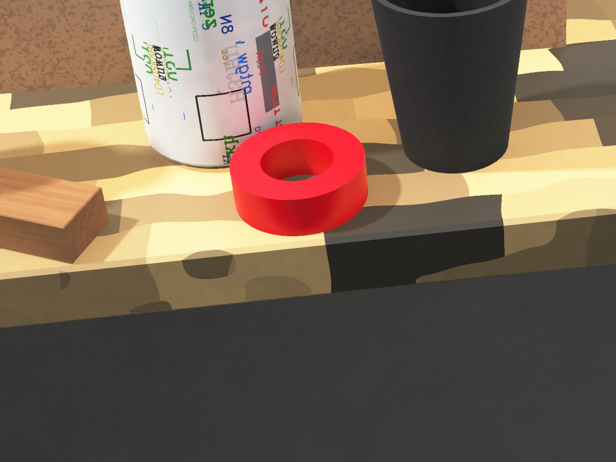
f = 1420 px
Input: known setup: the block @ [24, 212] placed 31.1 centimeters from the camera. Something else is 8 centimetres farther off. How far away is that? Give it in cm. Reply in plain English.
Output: Going by the figure you gave, it's 39.1 centimetres.
